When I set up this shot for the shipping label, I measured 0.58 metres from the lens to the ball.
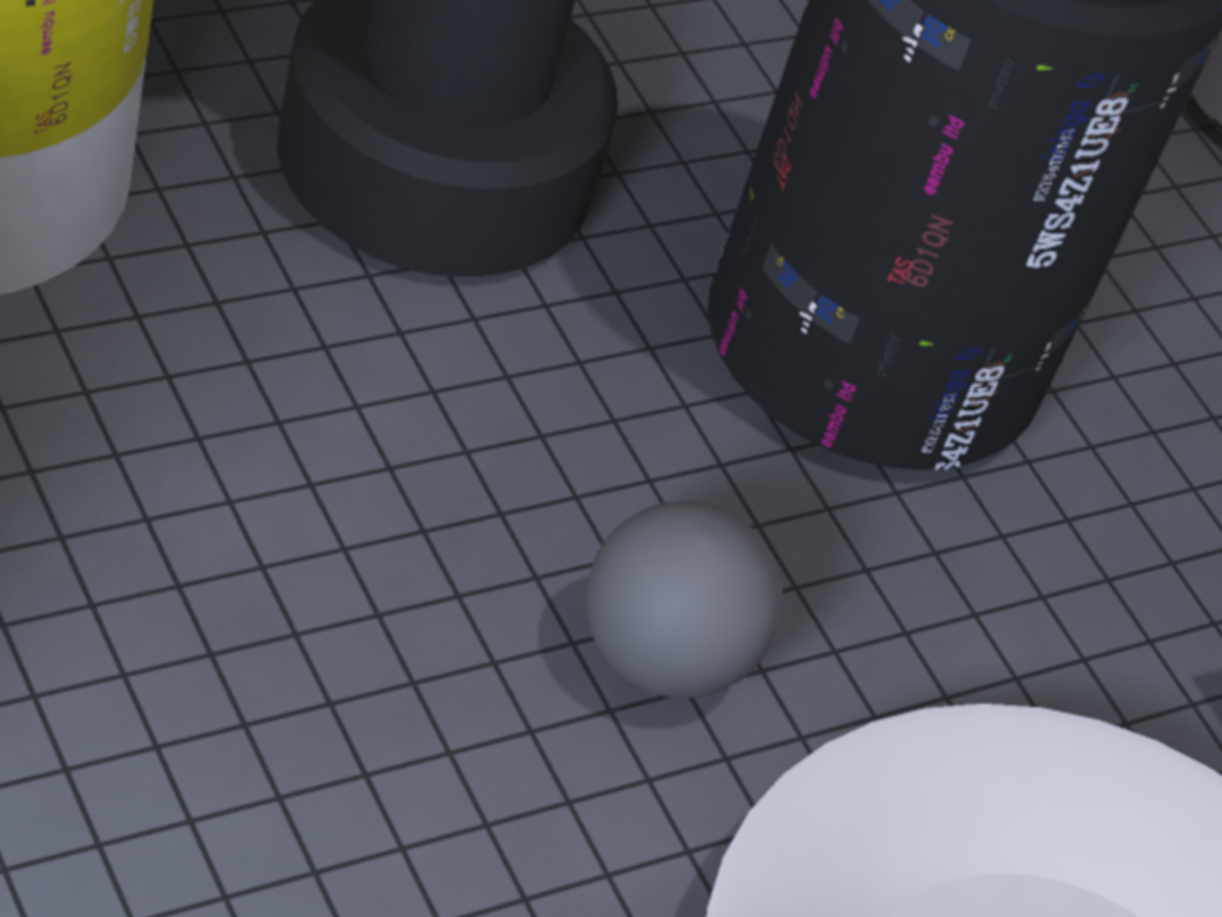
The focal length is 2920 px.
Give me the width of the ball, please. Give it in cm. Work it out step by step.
Depth = 58.0 cm (given)
Endpoints: (586, 600), (781, 600)
Size in the image = 781 - 586 = 195 px
Actual size = depth * size in the image / focal length = 58.0 * 195 / 2920 = 3.9 cm
